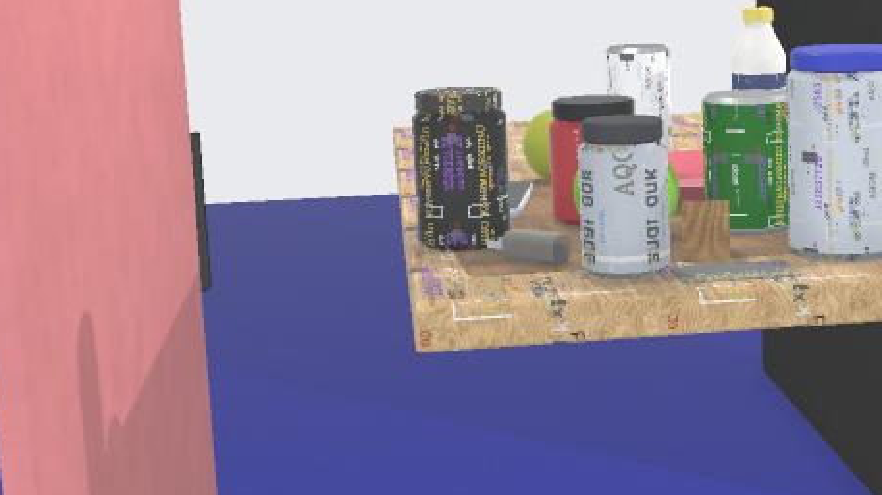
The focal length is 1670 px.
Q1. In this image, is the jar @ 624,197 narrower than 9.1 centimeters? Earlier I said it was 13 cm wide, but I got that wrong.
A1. yes

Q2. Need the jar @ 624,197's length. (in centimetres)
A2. 11.5 centimeters

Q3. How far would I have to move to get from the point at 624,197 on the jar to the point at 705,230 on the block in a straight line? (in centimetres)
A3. 9.6 centimeters

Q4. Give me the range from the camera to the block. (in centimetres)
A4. 124.2 centimeters

